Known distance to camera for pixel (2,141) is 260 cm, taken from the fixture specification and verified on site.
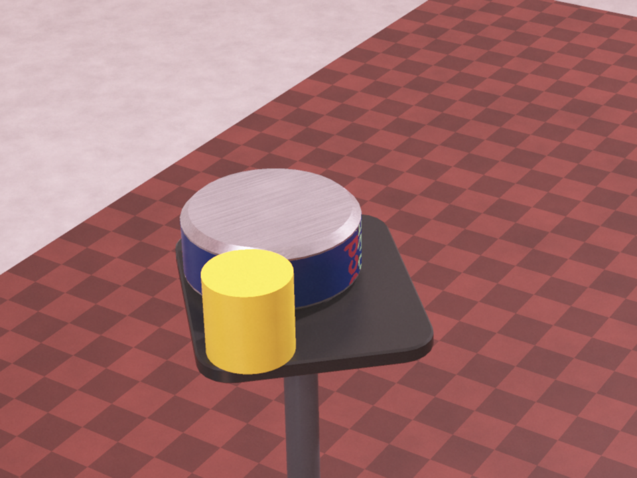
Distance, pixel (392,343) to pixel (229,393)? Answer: 29.2 cm
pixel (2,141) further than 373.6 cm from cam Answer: no
